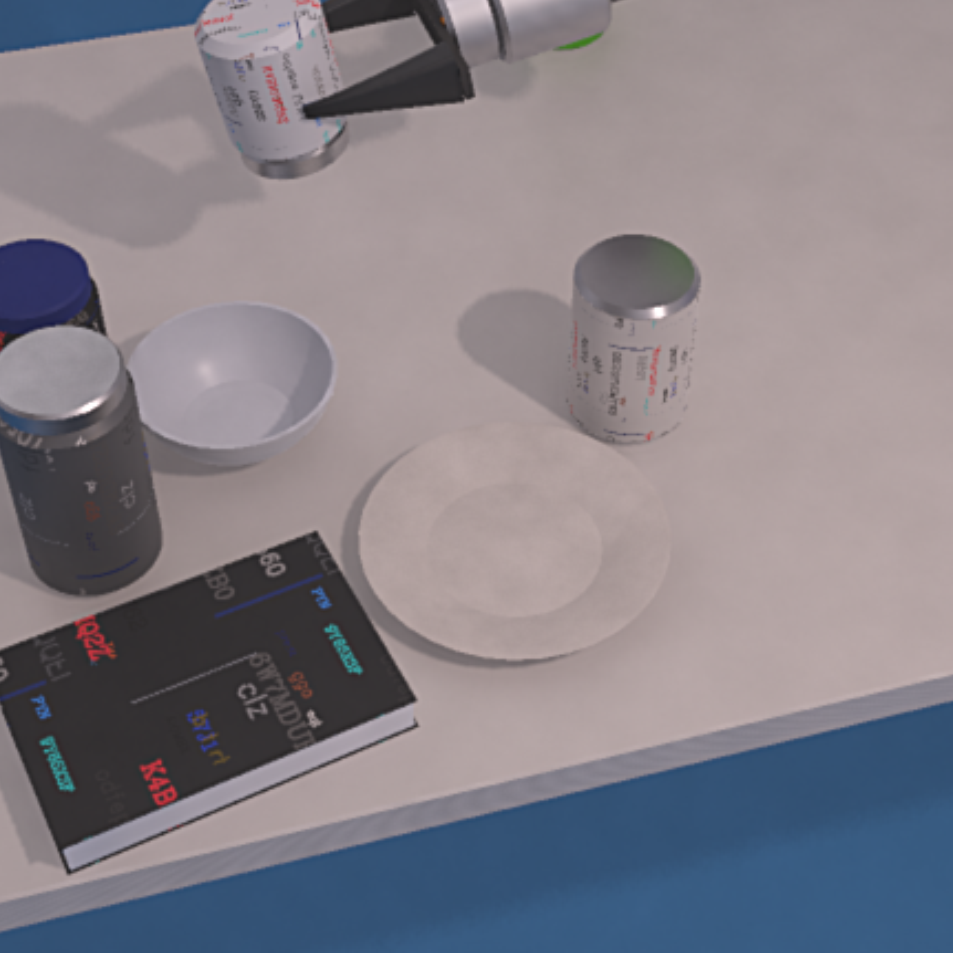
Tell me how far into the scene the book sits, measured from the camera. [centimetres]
approx. 95.2 centimetres
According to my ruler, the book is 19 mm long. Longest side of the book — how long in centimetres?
Roughly 19.1 centimetres. The 19 mm figure must have the wrong number or unit.
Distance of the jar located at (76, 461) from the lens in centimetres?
approx. 94.4 centimetres
